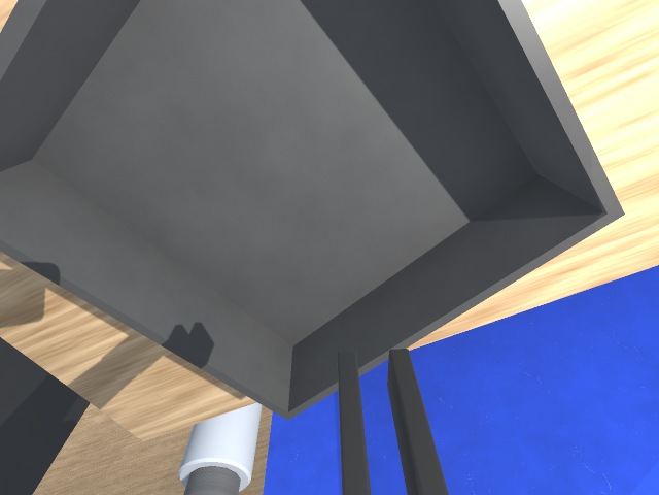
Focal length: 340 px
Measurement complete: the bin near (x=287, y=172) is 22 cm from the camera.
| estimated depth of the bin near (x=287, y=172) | 22 cm |
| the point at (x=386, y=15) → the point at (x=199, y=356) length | 22.6 cm |
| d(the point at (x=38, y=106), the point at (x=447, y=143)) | 22.5 cm |
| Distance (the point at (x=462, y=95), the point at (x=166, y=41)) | 16.9 cm |
